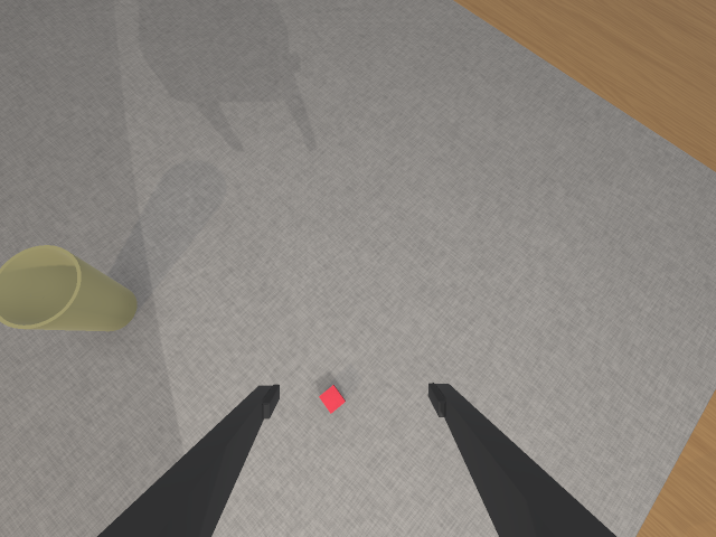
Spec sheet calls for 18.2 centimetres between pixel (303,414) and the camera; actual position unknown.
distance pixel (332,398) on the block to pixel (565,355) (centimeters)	25.9
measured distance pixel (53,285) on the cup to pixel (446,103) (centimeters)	50.3
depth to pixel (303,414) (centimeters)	35.7
